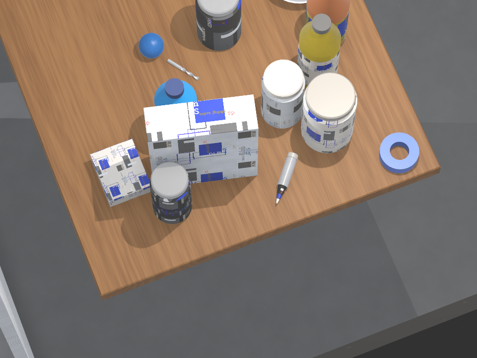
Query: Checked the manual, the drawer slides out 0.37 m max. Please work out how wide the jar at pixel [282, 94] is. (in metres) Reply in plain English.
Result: Probably around 0.07 m.
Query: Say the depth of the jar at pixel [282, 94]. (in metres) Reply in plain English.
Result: It's roughly 2.89 m from the lens.
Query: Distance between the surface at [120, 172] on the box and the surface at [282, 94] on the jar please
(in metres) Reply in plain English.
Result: Somewhere around 0.3 m.
